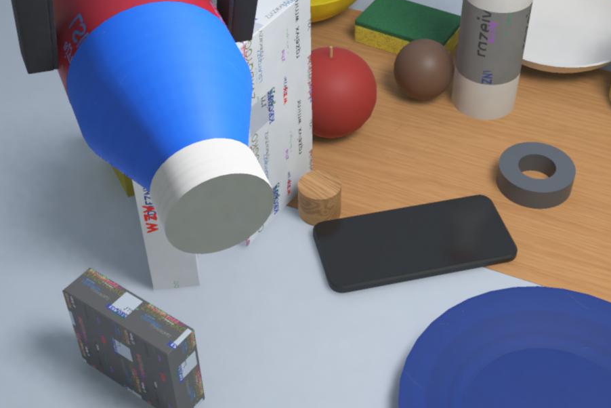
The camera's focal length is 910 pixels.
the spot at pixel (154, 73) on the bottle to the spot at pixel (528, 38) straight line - 75 cm
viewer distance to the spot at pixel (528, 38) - 93 cm
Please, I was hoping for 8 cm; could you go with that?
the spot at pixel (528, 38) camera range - 93 cm
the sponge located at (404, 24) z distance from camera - 91 cm
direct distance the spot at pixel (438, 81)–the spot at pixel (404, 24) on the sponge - 11 cm
